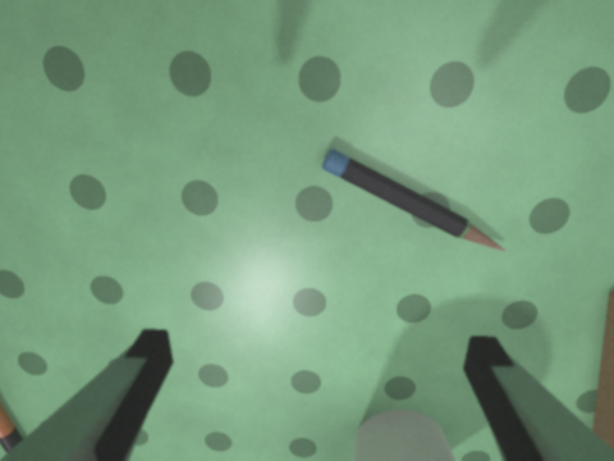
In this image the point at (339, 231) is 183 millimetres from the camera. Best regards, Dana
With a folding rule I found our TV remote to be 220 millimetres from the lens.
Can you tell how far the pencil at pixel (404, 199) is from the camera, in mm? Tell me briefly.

Depth: 165 millimetres.

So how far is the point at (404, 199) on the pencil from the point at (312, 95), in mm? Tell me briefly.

60 millimetres

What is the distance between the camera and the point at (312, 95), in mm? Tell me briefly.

Depth: 160 millimetres.

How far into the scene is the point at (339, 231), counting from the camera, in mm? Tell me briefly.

That's given as 183 millimetres.

